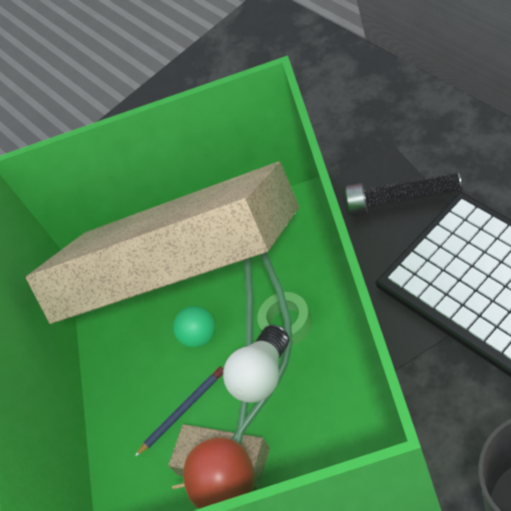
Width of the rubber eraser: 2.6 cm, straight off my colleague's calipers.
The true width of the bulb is 4 cm.
